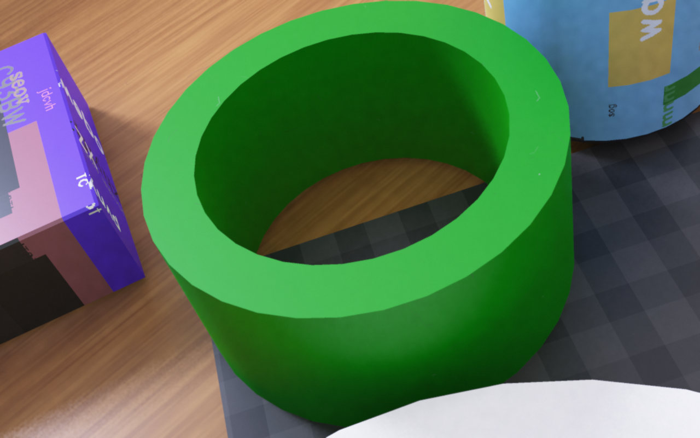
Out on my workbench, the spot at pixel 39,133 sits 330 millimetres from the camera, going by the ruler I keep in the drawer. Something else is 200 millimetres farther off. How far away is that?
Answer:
It works out to 530 millimetres.
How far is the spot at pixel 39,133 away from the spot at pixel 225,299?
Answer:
It comes to 136 millimetres.
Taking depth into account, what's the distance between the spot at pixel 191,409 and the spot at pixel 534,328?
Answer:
I get 114 millimetres.
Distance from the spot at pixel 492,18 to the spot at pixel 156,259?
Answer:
Straight line: 153 millimetres.
